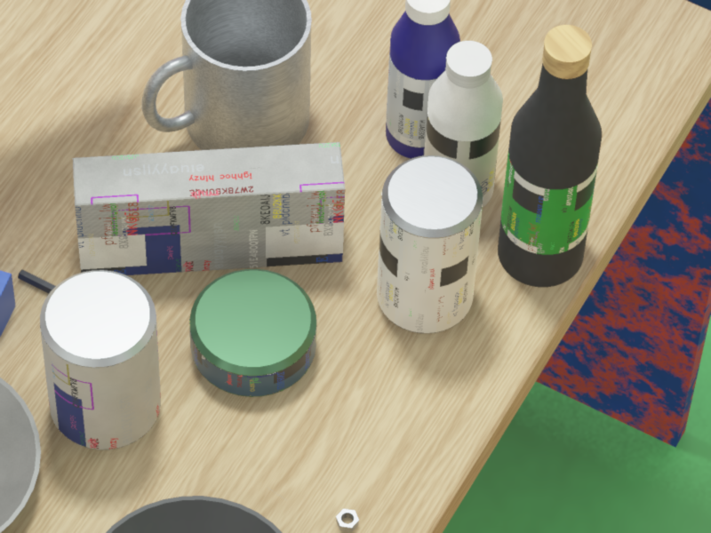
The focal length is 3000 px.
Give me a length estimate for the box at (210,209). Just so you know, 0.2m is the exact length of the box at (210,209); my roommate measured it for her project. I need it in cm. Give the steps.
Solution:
Physical size ≈ 20.0 cm (given)
So the length is 20.0 cm.
